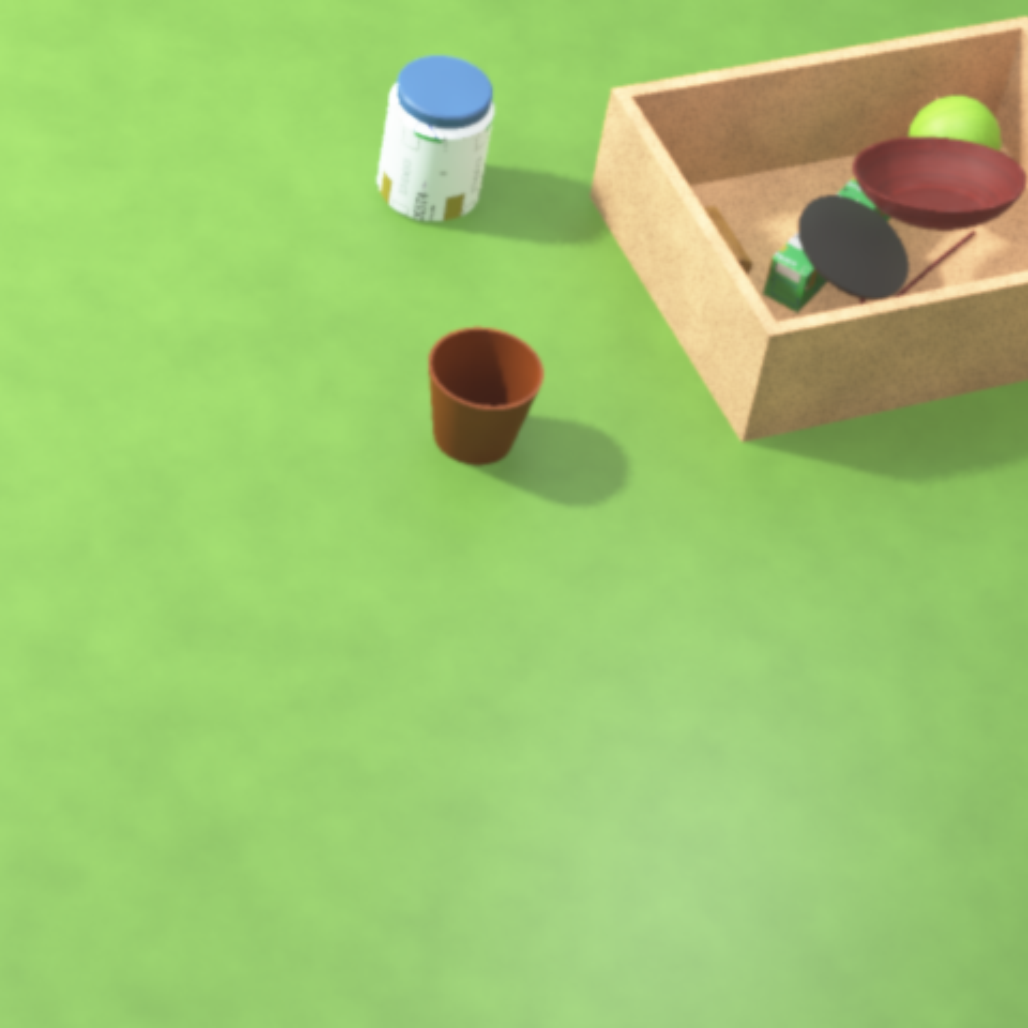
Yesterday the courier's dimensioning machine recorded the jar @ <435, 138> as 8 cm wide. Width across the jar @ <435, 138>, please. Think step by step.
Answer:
True size = 8.0 cm (from the question)
No estimate is needed, so the answer is 8.0 cm.
